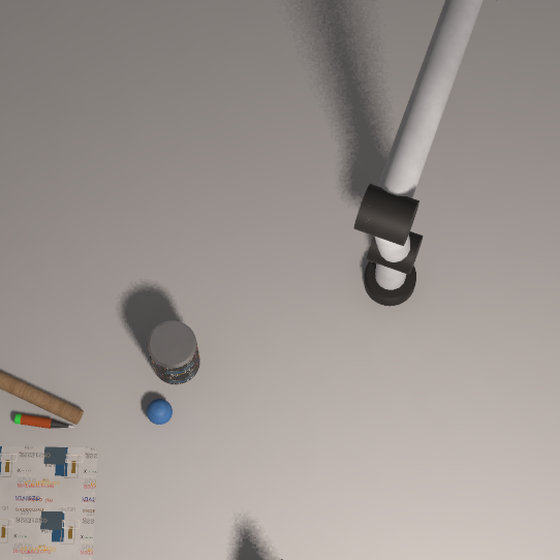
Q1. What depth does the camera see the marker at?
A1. Estimated at 2.98 m.

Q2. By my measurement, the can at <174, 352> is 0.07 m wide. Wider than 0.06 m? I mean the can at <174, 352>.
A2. yes

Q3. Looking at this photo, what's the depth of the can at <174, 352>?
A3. That's 2.94 m.

